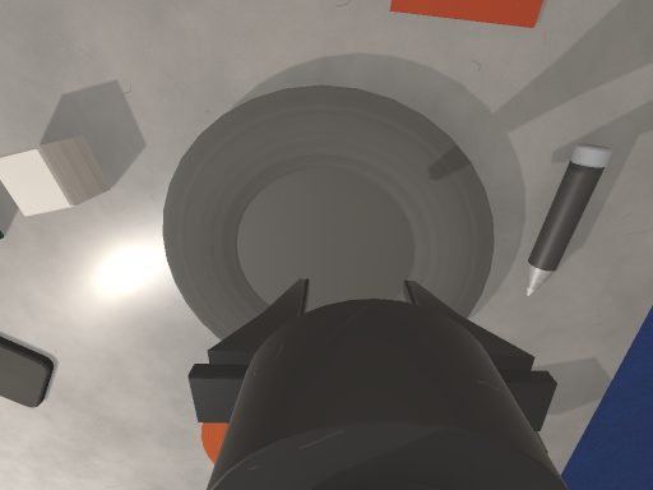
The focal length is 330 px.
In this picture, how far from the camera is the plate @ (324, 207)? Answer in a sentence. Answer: The plate @ (324, 207) has a depth from the camera of 21.2 cm.
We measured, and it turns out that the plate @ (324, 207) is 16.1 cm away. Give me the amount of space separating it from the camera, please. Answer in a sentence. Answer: Relative to the camera, the plate @ (324, 207) sits at a depth of 16.1 cm.
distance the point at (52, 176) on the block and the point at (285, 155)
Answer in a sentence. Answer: From the point at (52, 176) on the block to the point at (285, 155) it is 9.7 cm.
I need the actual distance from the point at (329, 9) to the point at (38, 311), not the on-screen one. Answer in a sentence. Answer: From the point at (329, 9) to the point at (38, 311) it is 24.3 cm.
